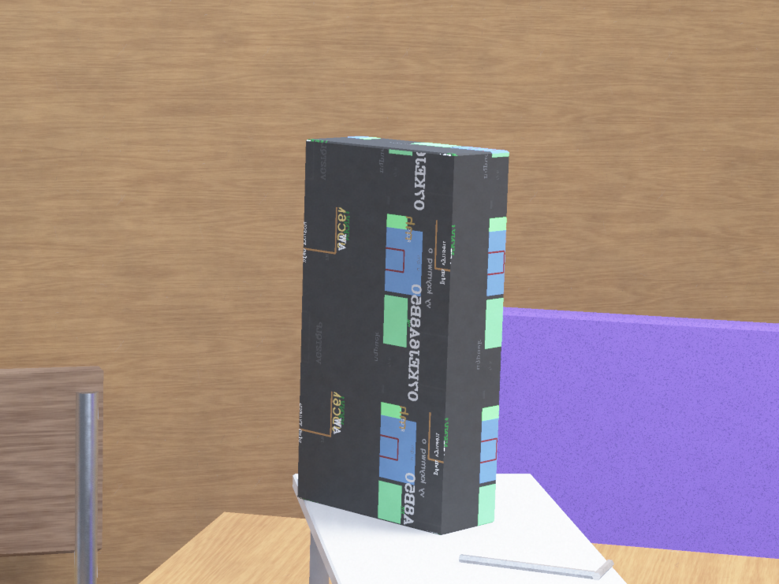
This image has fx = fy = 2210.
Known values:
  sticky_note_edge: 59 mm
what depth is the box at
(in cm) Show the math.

True span ~ 17.4 cm
Edges: (392, 522), (407, 141)
Span in pixels = sqrt((407 - 392)**2 + (522 - 141)**2) = 381 px
Depth = focal length * true span / span in pixels = 2210 * 17.4 / 381 = 100.9 cm
